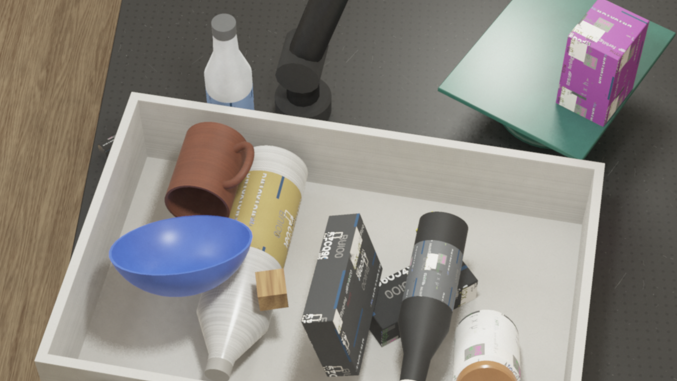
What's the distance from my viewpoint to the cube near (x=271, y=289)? 5.7 ft
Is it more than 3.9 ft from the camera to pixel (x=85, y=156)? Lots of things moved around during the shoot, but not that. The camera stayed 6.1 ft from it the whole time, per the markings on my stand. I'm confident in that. yep
